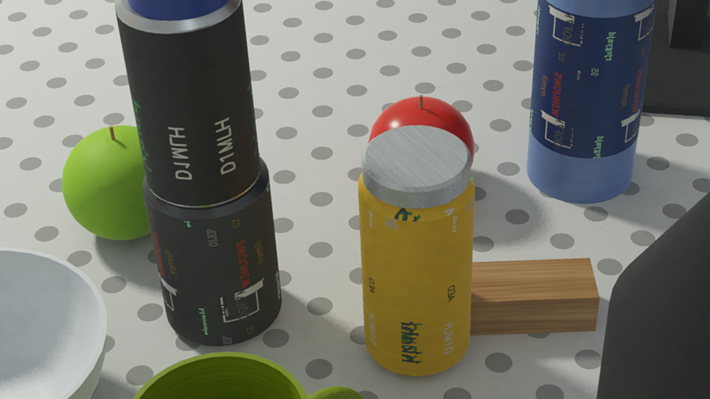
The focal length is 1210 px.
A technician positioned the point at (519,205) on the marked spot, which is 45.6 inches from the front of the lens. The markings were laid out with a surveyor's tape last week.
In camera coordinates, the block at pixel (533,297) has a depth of 39.5 inches.
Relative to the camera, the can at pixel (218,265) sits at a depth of 37.9 inches.
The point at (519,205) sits 45.6 inches from the camera.
